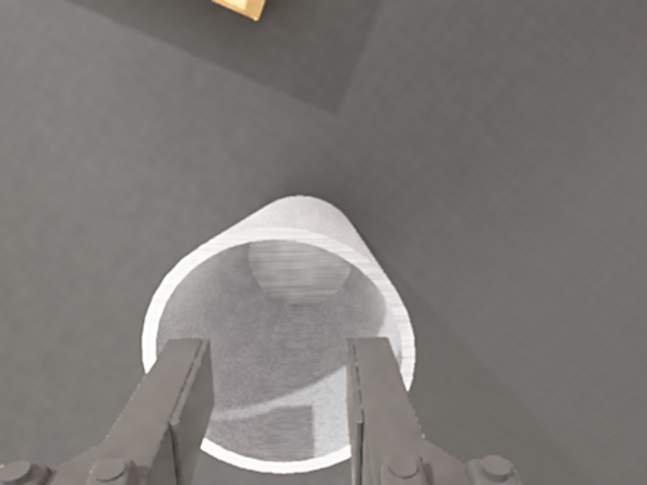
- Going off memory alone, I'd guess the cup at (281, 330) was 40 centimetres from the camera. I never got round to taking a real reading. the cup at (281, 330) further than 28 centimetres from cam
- No.
